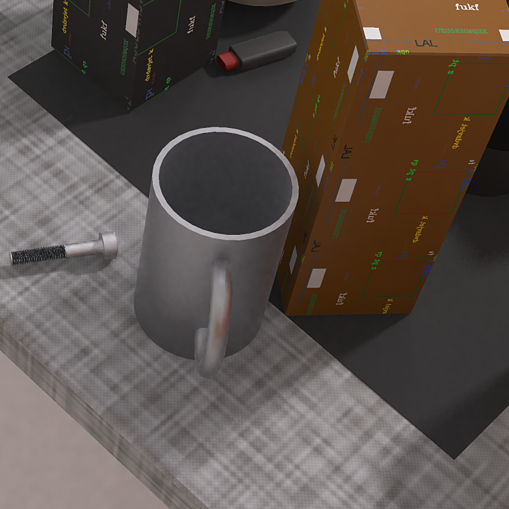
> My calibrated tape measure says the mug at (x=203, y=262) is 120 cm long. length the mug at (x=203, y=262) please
About 120 millimeters, going by the photo. Is 120 cm a typo?
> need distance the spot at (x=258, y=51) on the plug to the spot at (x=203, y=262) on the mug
about 234 millimeters
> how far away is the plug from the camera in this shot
about 784 millimeters
